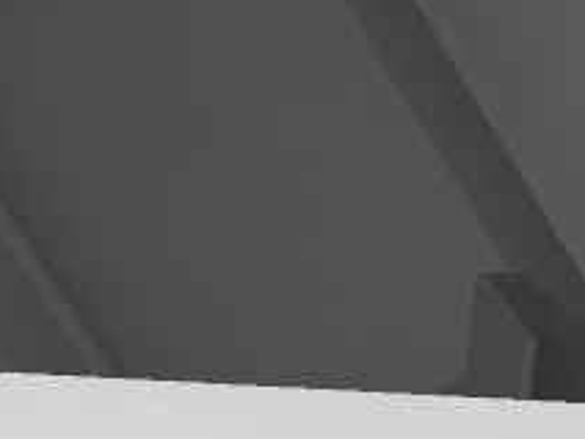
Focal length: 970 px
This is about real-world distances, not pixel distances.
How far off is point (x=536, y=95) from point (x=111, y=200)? 13.1 cm
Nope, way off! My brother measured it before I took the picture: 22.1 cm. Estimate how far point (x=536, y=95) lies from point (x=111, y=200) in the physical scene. 22.1 cm
